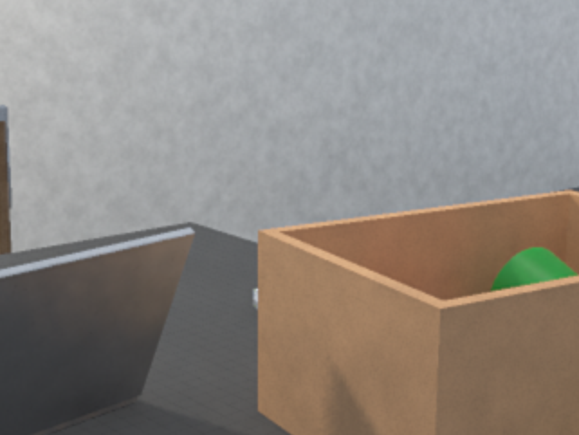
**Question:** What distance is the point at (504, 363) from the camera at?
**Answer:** 80.6cm

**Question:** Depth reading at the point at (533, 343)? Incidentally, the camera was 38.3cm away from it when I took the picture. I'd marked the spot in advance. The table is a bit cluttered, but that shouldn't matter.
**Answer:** 38.3cm

